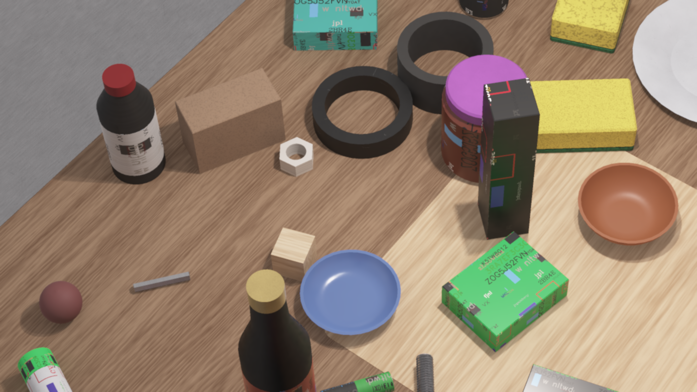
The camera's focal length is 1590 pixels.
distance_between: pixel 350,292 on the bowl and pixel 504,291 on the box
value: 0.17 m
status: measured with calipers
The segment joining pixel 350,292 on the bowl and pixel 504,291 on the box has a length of 0.17 m.
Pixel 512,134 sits 1.63 m from the camera.
